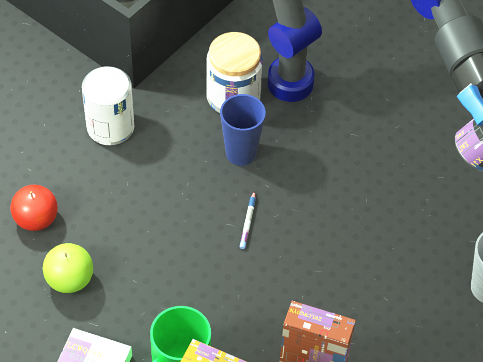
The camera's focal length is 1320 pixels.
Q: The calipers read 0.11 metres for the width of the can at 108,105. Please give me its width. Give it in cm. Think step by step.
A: Physical size = 11.0 cm (as stated)
No estimate is needed, so the answer is 11.0 cm.
